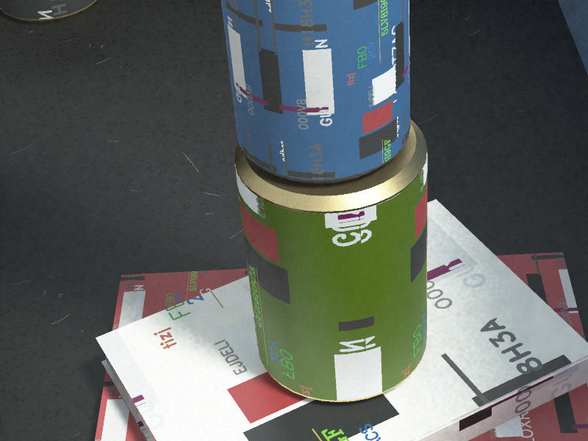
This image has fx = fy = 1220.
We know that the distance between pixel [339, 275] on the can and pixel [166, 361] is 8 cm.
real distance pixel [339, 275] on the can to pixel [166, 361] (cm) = 8
